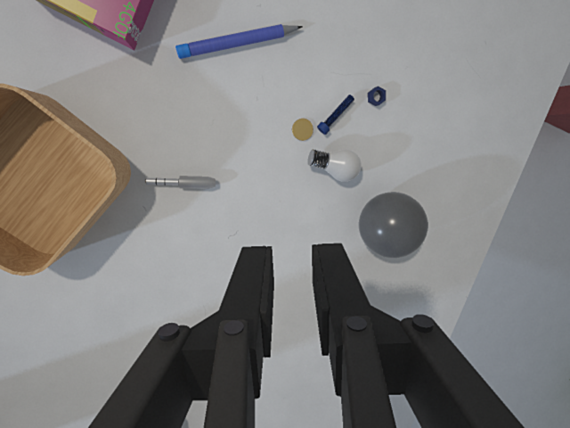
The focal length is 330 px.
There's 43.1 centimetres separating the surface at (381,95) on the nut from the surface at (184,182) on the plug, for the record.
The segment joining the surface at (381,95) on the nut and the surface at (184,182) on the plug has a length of 43.1 centimetres.
